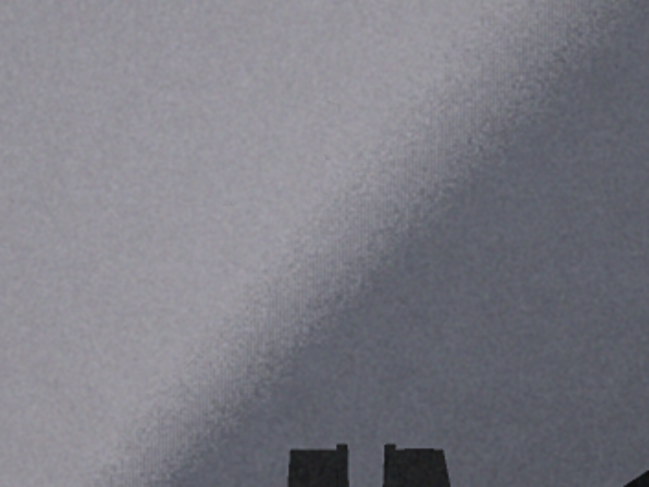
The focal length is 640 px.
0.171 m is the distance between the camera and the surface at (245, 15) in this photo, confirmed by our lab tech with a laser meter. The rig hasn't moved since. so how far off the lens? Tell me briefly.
0.171 m from the camera.
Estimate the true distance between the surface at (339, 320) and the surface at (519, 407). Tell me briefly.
Straight line: 0.08 m.
